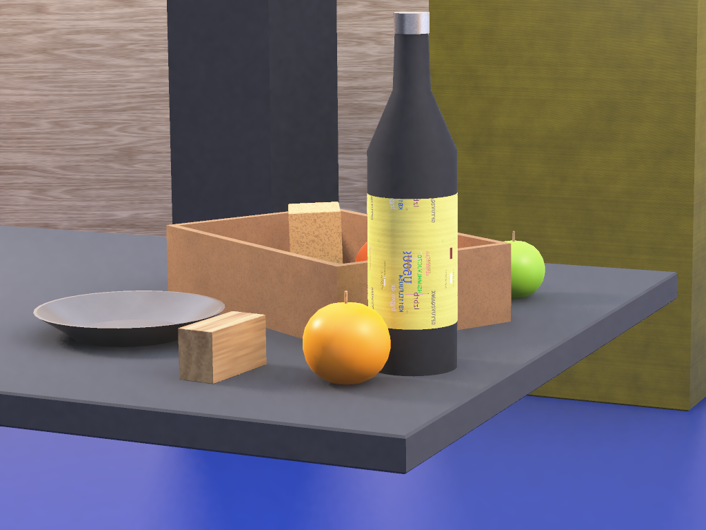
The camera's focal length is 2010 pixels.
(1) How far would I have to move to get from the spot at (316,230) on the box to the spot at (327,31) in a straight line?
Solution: 2.53 metres
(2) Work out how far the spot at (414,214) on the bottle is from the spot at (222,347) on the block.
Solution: 0.19 metres
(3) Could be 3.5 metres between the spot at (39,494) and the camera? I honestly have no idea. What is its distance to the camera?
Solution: 3.56 metres
